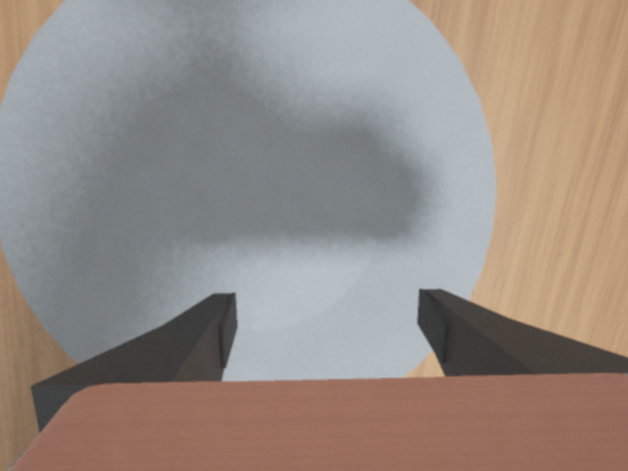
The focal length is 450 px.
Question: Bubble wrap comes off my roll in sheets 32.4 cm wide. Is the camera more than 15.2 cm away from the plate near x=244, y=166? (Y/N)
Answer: Y.

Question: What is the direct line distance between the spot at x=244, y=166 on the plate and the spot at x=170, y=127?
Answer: My estimate is 3.8 cm.

